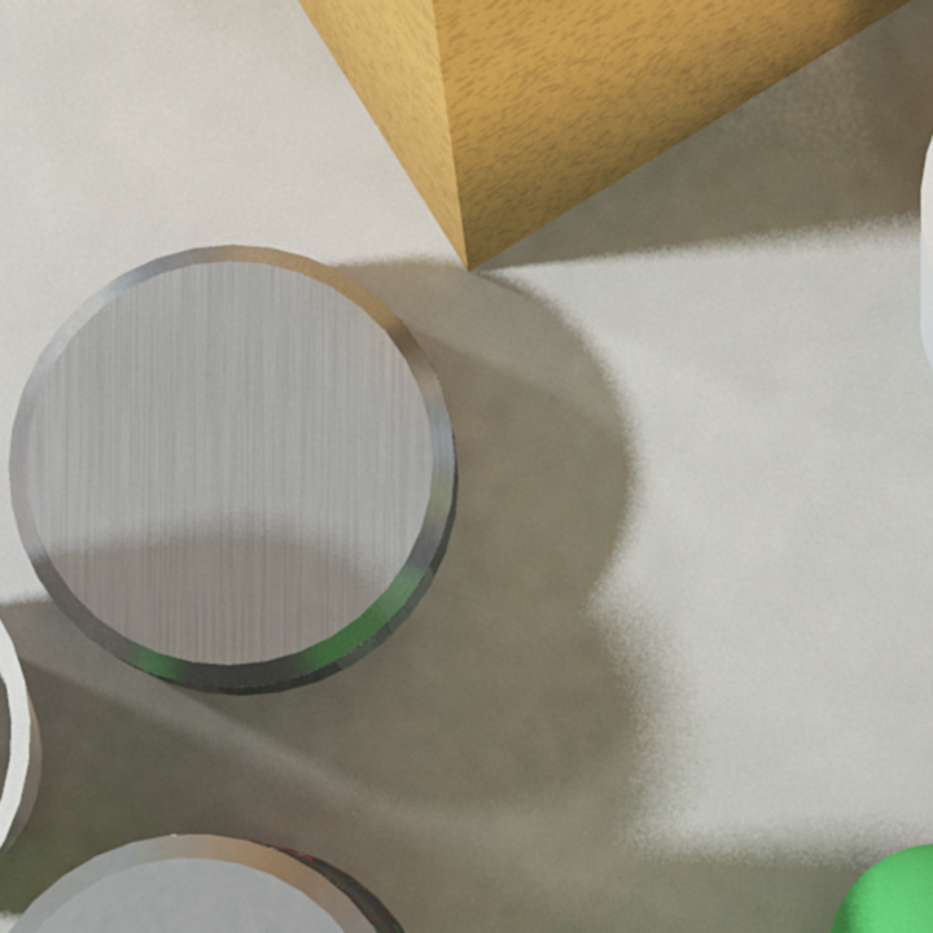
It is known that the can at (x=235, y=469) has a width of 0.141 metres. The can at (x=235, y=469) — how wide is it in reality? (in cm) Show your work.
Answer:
Actual span ≈ 14.1 cm, as given
There's nothing to calculate: the width is 14.1 cm.
